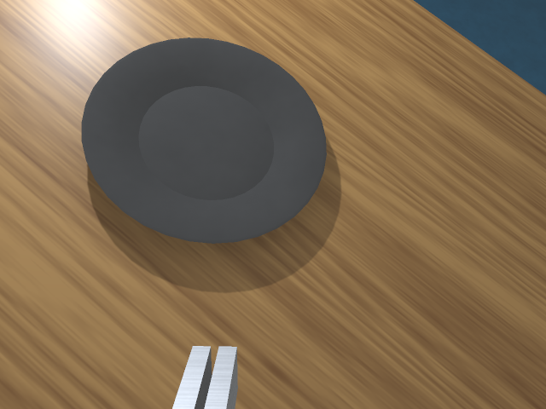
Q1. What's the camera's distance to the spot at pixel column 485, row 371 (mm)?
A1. 418

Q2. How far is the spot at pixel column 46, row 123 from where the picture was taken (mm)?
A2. 430

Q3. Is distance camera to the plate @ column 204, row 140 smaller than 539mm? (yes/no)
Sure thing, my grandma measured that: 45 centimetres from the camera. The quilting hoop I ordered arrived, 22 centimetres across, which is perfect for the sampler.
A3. yes

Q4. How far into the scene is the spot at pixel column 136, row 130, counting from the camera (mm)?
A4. 438

